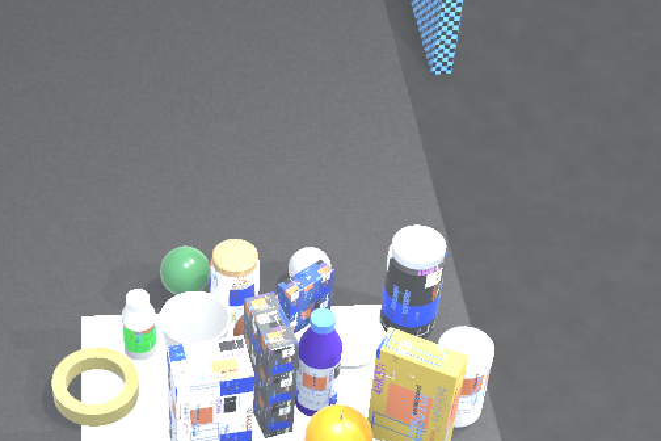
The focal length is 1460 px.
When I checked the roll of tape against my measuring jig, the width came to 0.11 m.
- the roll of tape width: 0.11 m
